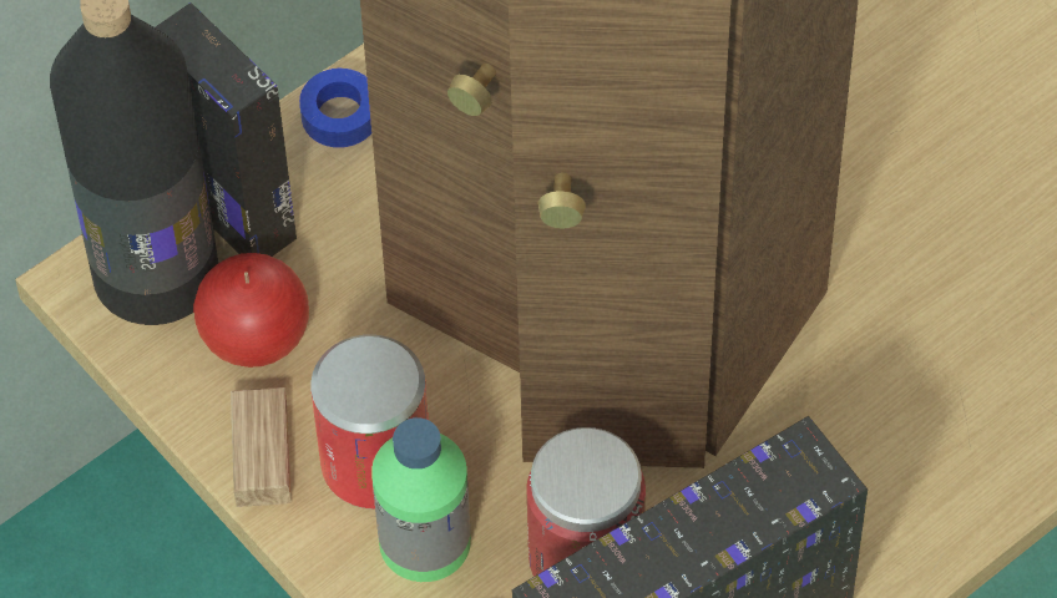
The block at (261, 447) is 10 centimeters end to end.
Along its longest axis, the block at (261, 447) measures 10 centimeters.
